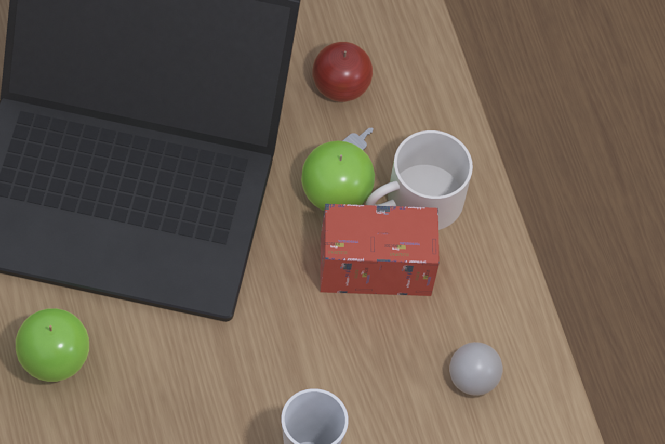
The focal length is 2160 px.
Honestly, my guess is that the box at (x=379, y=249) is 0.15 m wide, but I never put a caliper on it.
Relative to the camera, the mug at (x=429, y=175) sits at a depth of 2.45 m.
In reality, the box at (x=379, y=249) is 0.13 m wide.
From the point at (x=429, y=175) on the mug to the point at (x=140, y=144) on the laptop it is 0.33 m.
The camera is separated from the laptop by 2.43 m.
